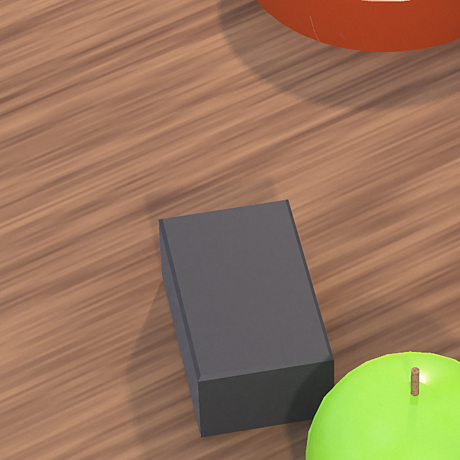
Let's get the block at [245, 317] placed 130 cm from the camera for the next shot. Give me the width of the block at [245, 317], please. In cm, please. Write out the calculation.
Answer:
Depth ≈ 96.5 cm
Edges: (176, 333), (316, 300)
Size in pixels = √((316 - 176)² + (333 - 300)²) = 144 px
Focal length ≈ 3010 px
Actual size = depth × size in pixels / focal length = 96.5 × 144 / 3010 = 4.6 cm
